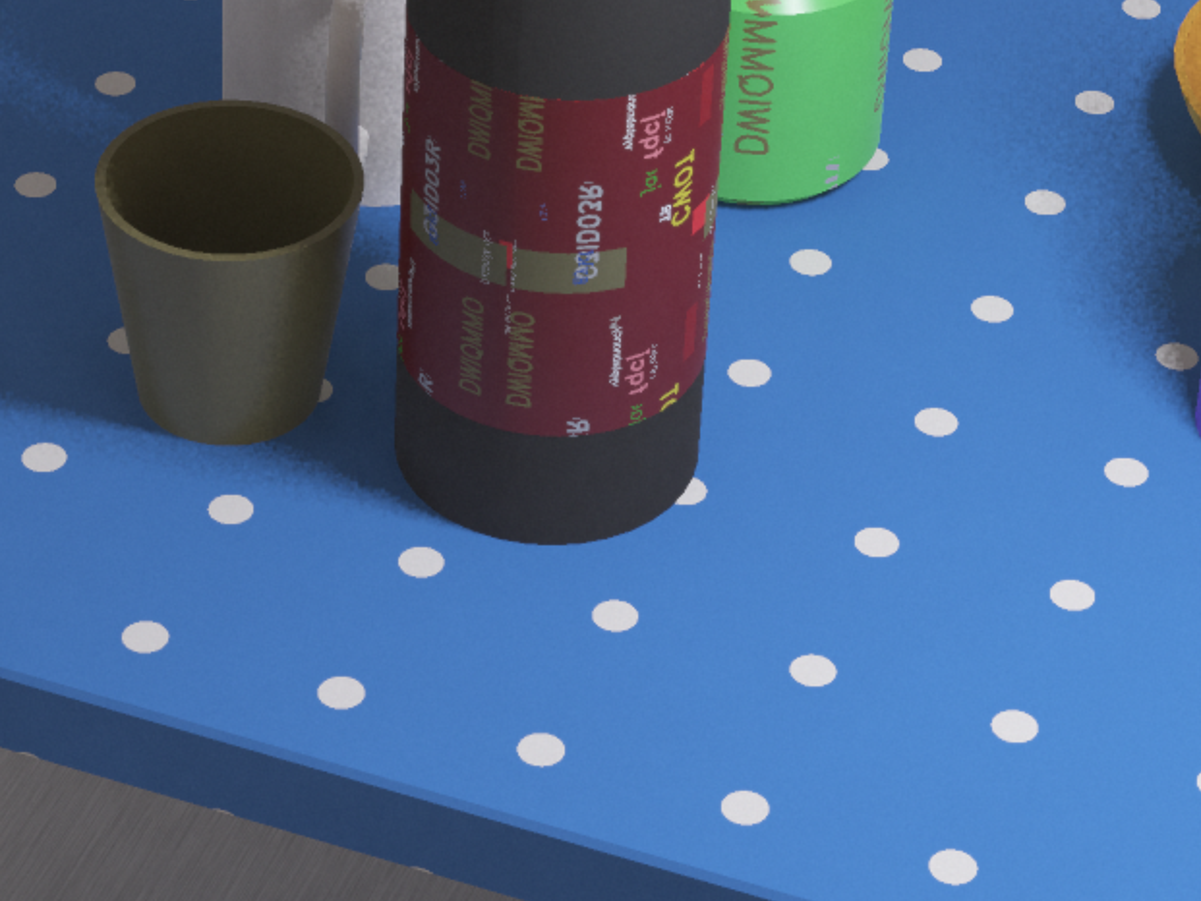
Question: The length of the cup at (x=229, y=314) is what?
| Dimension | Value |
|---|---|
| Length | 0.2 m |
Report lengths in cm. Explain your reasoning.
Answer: Actual size ≈ 20.0 cm (your figure)
There's nothing to calculate: the length is 20.0 cm.
